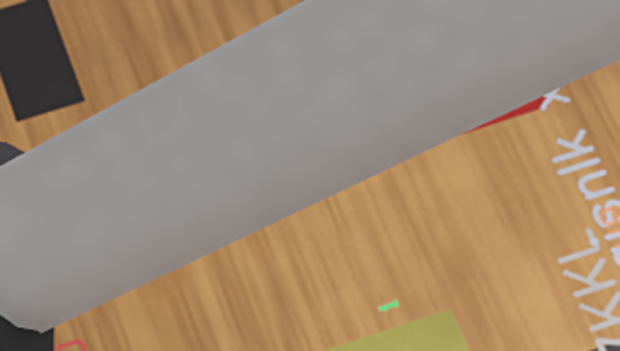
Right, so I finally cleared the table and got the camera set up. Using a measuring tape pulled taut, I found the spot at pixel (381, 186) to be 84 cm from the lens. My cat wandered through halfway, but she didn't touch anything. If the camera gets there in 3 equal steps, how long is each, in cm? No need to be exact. 28 cm
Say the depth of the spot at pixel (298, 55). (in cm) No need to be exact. 43 cm
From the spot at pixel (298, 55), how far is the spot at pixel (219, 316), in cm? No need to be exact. 39 cm
